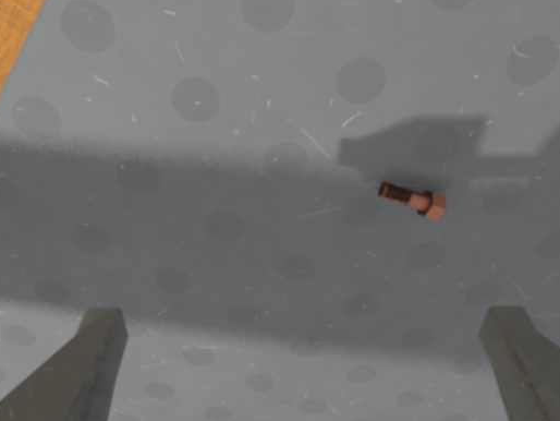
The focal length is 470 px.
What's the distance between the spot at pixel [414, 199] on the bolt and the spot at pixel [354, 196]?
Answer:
That's roughly 28 mm.
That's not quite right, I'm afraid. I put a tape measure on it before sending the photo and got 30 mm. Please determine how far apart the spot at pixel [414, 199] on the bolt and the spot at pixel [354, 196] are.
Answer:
Using the given value, 30 mm.
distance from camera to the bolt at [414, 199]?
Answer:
237 mm.
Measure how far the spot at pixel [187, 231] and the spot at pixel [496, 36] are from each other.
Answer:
I get 175 mm.
